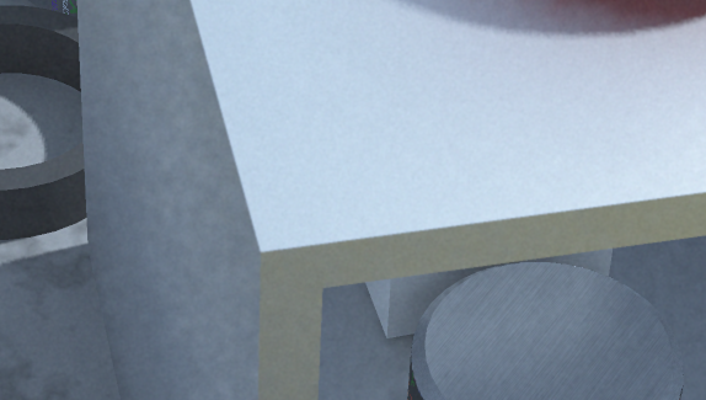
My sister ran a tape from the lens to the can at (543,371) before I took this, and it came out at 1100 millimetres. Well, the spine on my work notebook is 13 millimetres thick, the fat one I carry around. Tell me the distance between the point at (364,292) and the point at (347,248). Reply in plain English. It comes to 478 millimetres.
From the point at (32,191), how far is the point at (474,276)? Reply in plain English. 211 millimetres
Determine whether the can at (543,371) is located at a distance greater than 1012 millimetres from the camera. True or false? true
